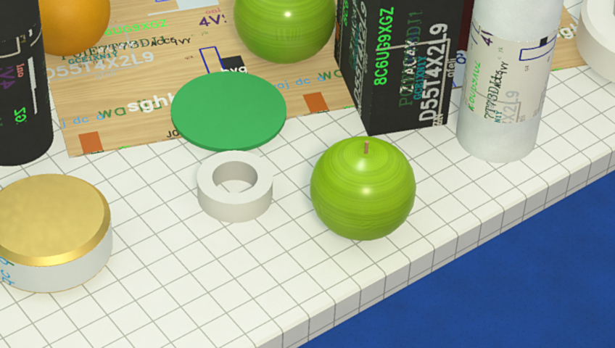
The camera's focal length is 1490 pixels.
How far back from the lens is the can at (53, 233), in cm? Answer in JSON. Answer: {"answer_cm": 97.6}
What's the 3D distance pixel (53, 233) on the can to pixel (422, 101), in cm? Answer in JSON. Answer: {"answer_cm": 29}
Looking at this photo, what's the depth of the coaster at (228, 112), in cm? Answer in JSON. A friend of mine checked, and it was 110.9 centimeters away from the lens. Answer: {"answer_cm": 110.9}
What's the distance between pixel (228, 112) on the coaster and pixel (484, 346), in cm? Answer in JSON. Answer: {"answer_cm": 79}
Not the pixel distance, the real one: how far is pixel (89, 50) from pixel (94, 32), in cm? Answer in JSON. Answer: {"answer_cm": 3.7}
